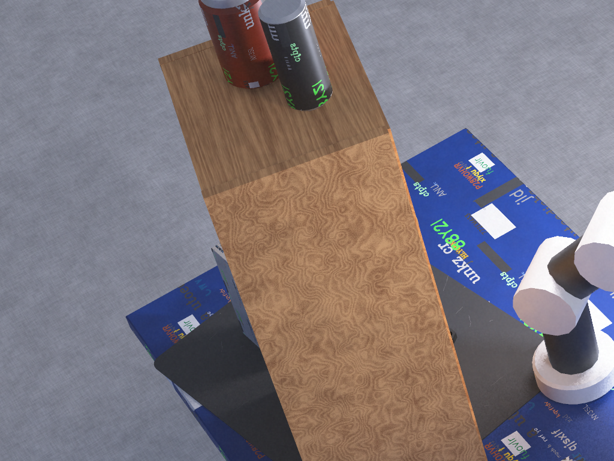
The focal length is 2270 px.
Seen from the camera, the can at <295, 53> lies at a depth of 247cm.
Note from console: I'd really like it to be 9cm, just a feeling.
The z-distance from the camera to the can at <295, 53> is 247cm.
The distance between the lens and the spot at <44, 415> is 415cm.
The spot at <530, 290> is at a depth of 279cm.
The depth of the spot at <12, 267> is 447cm.
